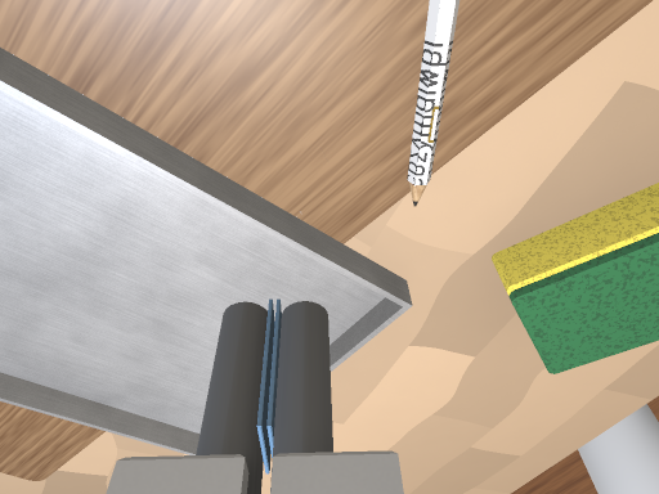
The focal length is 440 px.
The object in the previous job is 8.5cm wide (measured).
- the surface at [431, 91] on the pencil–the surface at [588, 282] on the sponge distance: 10.3cm
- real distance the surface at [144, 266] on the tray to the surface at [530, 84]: 18.1cm
